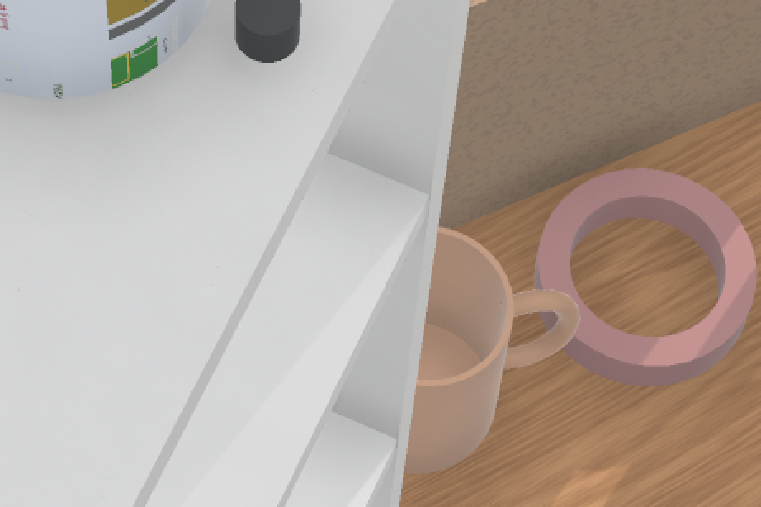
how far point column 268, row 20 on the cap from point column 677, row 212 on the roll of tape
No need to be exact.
Approximately 73 centimeters.
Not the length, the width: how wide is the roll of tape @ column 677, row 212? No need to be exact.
Approximately 11 centimeters.
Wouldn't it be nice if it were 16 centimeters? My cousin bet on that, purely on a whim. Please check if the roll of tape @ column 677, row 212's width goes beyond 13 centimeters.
No.
